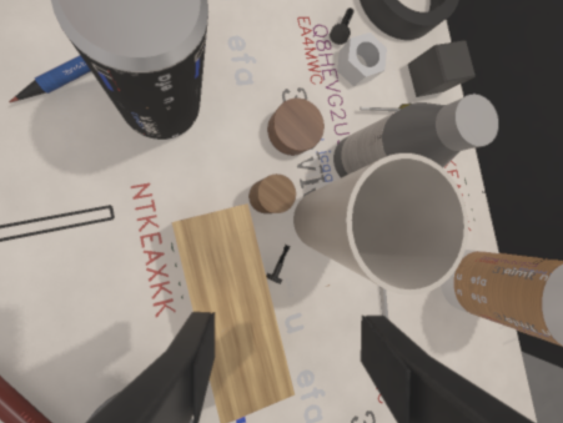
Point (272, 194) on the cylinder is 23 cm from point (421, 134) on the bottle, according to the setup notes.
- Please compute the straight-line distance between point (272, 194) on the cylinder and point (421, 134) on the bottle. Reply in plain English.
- It comes to 23 cm.
